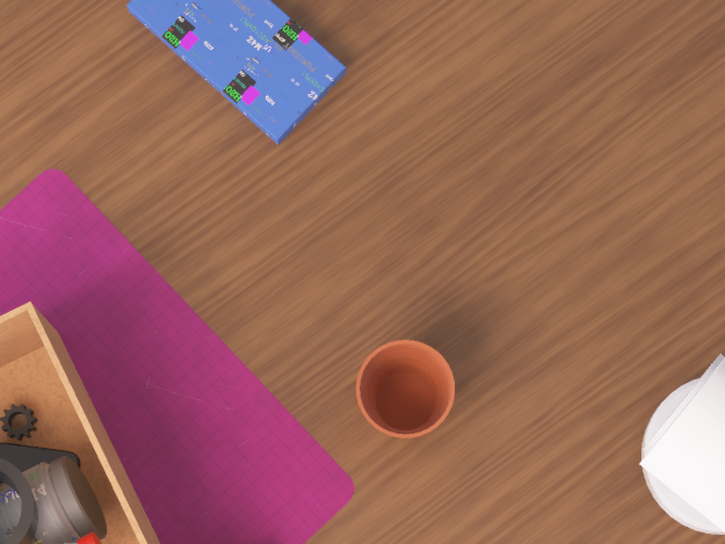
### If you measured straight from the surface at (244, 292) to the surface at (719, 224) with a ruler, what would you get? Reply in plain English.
About 0.4 m apart.

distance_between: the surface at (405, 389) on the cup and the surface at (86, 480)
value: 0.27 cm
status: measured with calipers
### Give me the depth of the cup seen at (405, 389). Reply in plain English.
Its depth is about 2.2 m.

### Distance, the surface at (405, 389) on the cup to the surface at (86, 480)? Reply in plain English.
Roughly 0.27 m. The 0.27 cm figure must have the wrong number or unit.

